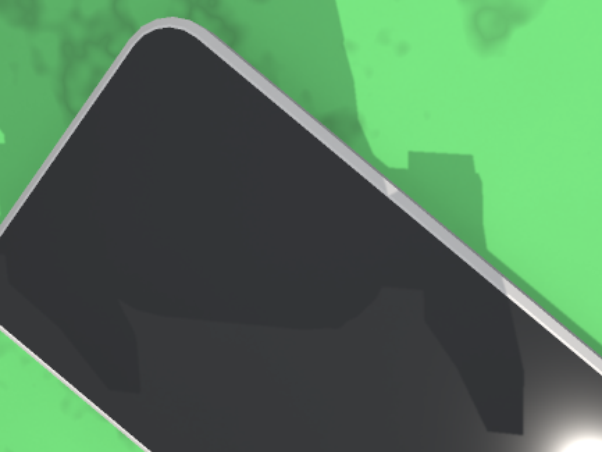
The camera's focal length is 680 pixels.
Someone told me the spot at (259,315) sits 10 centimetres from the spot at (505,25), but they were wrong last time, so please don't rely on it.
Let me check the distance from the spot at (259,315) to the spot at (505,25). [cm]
6.8 cm.

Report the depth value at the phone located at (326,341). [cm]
12.4 cm.

